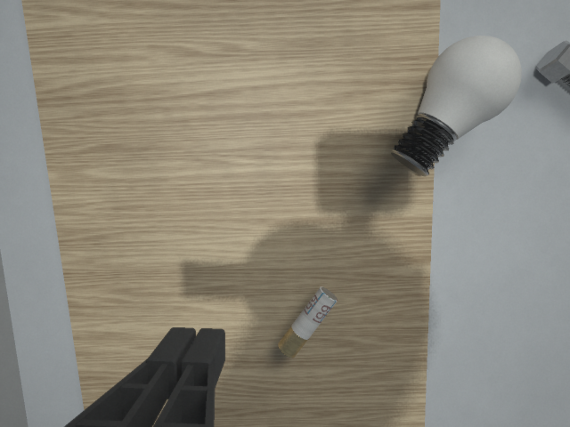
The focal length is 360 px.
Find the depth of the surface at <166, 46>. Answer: 0.217 m
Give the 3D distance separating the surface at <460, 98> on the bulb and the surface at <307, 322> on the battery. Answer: 0.157 m
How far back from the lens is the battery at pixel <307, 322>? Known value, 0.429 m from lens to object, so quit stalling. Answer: 0.429 m
